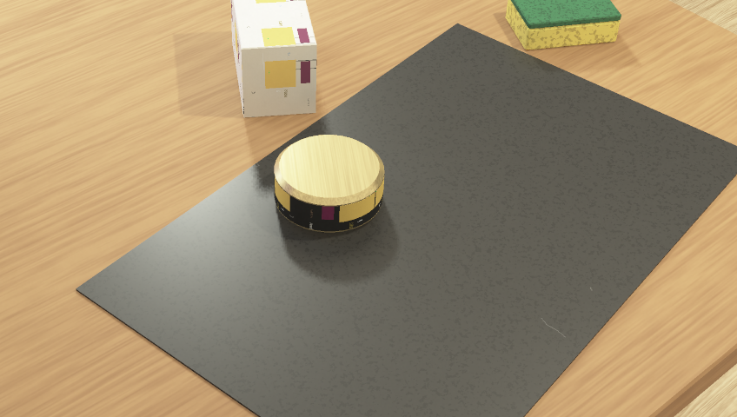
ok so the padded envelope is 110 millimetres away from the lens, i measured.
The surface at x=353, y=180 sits 858 millimetres from the camera.
